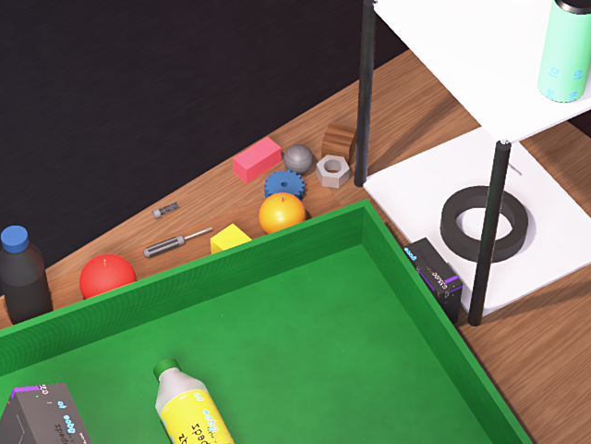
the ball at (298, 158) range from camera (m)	1.88
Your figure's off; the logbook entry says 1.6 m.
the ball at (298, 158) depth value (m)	1.6
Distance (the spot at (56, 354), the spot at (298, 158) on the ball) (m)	0.35
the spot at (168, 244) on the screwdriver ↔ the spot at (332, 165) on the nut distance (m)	0.21
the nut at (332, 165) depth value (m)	1.62
